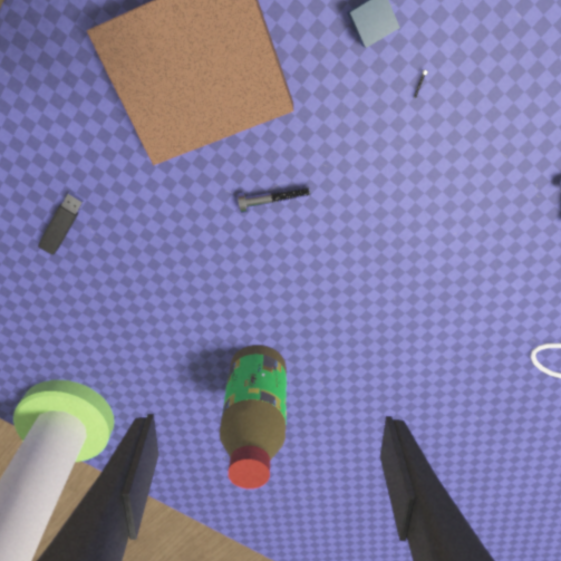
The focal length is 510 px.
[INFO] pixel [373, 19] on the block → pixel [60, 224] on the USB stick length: 26.9 centimeters
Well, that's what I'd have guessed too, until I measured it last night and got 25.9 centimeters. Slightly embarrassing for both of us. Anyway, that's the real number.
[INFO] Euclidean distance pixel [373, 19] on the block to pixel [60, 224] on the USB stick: 25.9 centimeters
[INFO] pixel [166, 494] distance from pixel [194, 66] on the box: 42.4 centimeters
